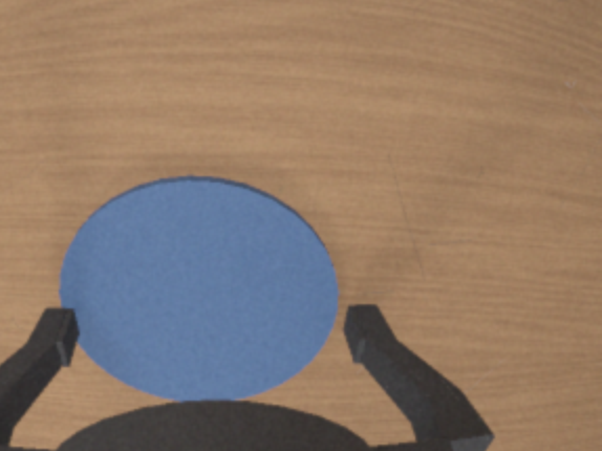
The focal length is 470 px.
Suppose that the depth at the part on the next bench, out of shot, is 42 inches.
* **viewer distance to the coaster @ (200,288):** 6 inches
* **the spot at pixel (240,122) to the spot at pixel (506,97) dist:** 3 inches
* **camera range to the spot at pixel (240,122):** 5 inches
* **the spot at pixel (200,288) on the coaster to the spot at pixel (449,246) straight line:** 3 inches
